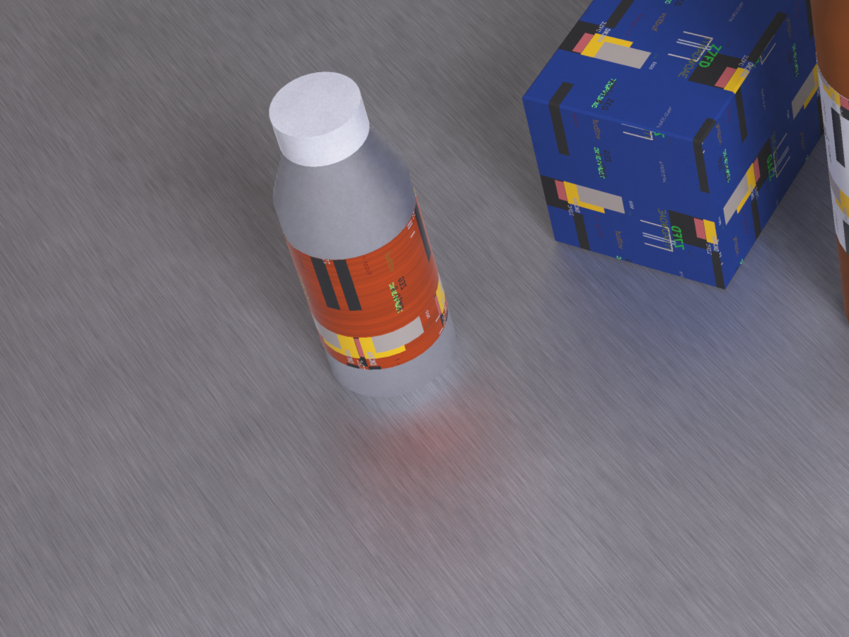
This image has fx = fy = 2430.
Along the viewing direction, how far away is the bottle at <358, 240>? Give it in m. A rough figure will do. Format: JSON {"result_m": 0.79}
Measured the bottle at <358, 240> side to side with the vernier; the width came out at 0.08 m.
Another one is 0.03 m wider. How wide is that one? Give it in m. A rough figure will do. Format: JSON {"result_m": 0.11}
